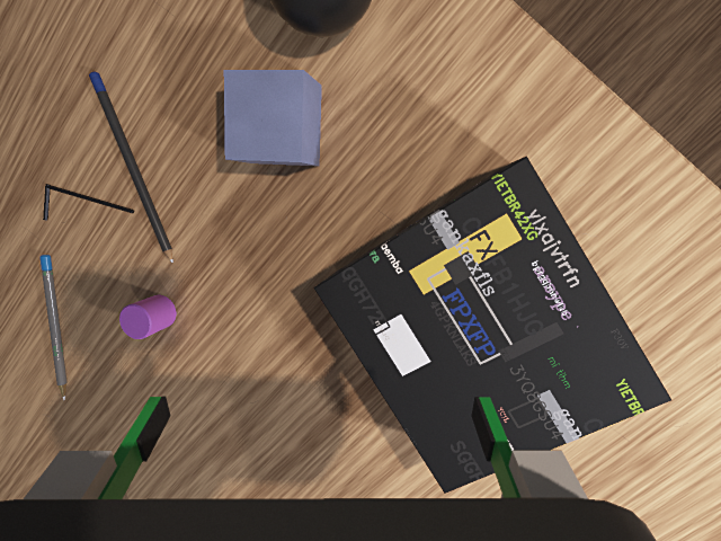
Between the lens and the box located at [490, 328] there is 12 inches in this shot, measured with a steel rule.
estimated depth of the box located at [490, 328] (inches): 12
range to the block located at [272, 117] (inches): 13.1
